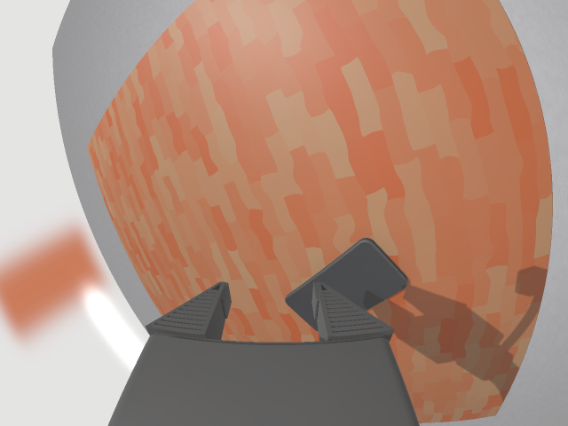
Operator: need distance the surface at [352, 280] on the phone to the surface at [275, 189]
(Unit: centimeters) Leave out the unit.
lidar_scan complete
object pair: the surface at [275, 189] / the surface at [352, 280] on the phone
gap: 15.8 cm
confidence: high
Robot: 15.8
